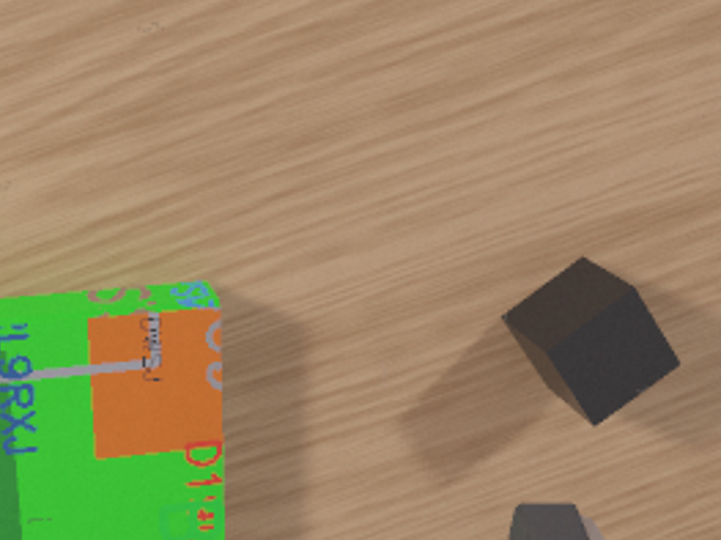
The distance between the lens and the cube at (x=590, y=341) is 22.5 centimeters.
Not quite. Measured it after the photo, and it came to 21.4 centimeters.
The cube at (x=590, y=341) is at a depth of 21.4 centimeters.
